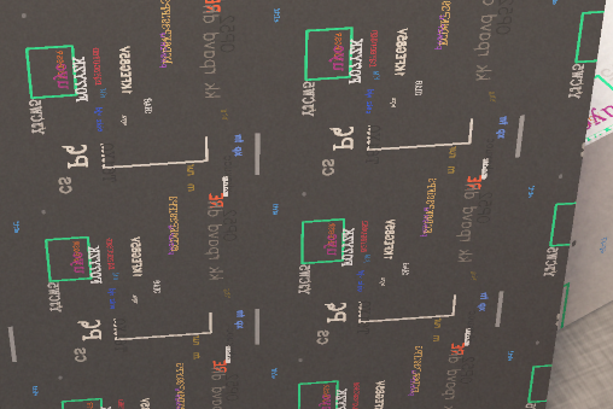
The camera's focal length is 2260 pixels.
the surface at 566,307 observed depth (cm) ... 71
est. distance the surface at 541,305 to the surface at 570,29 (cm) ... 9.4
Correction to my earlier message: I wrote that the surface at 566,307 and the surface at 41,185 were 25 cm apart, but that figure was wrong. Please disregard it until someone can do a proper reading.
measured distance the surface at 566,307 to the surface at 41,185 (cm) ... 23.7
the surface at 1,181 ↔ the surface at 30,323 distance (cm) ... 5.1
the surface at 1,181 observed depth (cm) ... 52.2
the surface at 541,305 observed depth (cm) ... 57.6
